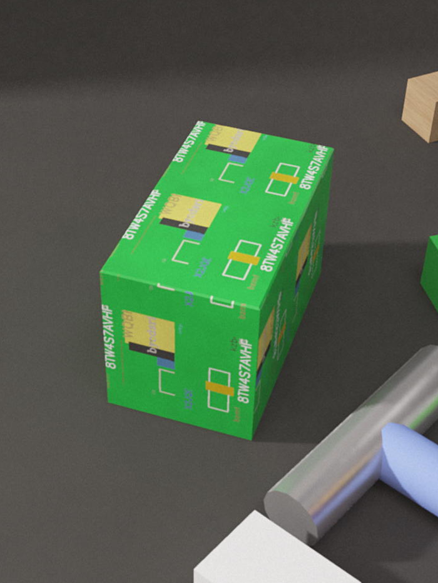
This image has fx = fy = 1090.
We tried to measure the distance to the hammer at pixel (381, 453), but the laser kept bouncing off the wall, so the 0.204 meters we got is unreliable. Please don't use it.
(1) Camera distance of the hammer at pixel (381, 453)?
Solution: 0.439 meters
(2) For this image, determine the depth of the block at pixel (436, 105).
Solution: 0.633 meters
